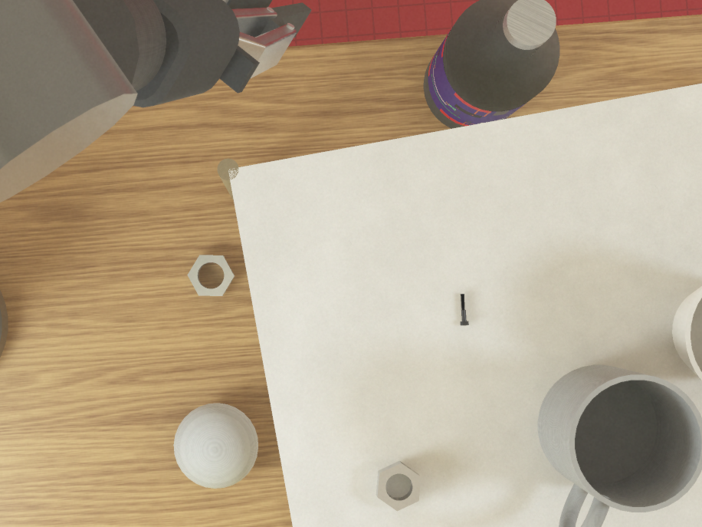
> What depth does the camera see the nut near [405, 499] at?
roughly 0.949 m
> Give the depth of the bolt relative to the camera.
roughly 0.962 m
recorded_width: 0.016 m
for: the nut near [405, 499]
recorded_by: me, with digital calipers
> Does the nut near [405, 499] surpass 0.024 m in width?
no
